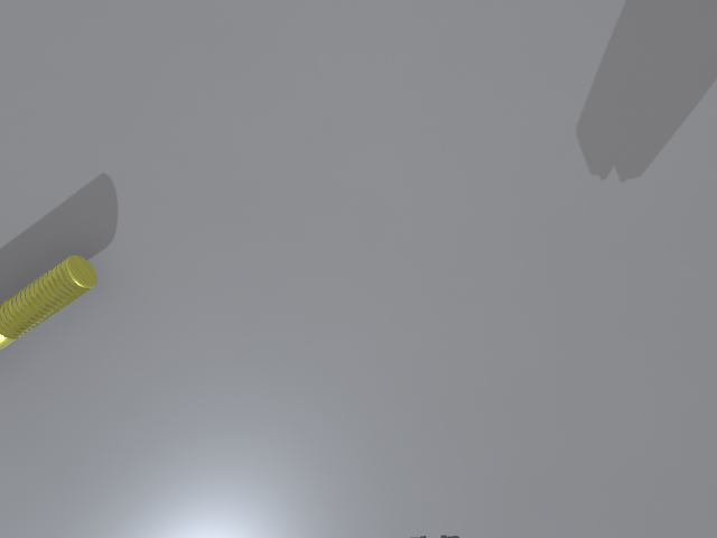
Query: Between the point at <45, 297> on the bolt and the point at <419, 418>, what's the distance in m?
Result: 0.103 metres.
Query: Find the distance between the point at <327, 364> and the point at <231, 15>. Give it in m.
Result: 0.091 metres.
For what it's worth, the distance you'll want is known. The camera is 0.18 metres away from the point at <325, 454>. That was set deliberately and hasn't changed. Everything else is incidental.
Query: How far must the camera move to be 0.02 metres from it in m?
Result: 0.16 metres.
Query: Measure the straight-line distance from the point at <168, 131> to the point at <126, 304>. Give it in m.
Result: 0.05 metres.
